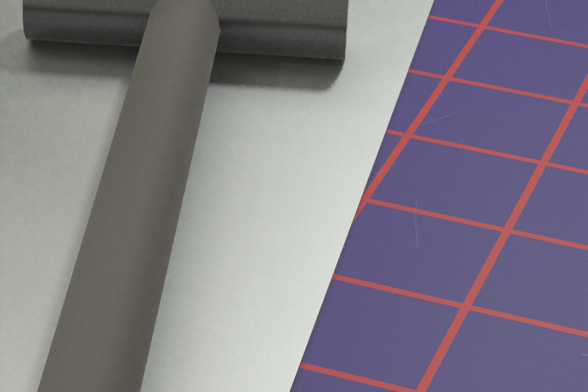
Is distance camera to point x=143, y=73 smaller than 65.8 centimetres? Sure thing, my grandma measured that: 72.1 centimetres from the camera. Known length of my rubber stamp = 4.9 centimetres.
No
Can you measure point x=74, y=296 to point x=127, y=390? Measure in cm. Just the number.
4.6
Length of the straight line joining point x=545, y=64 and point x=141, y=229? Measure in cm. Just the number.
24.2
